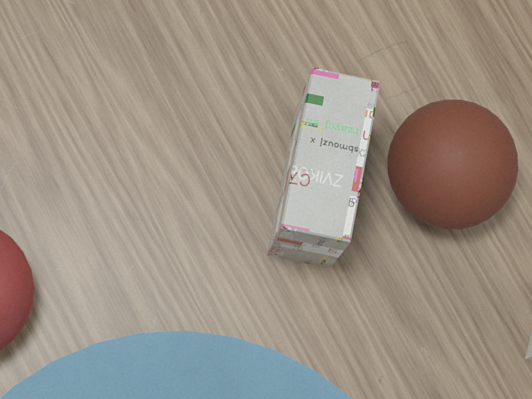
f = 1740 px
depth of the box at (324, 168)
27.5 inches
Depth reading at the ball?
28.6 inches
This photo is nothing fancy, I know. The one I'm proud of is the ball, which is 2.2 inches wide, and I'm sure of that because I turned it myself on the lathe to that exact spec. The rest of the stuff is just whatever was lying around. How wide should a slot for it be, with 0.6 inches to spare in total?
2.8 inches
